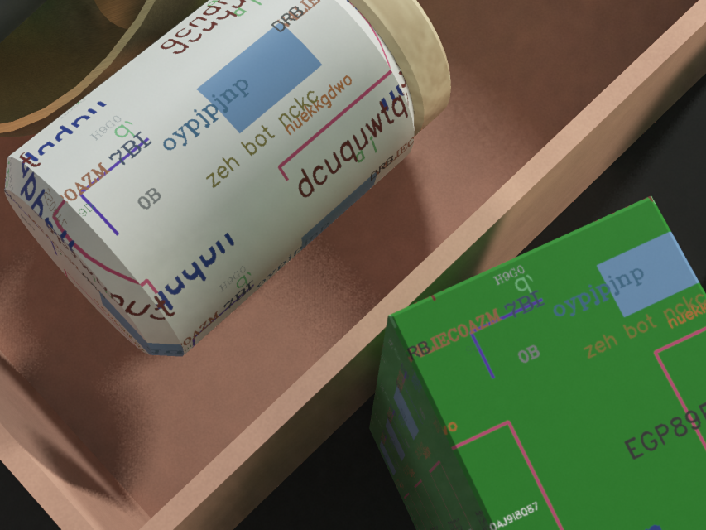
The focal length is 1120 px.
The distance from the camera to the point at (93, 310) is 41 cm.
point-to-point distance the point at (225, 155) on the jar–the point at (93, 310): 15.4 cm
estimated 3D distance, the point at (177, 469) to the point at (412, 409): 17.6 cm
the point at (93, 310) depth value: 41 cm
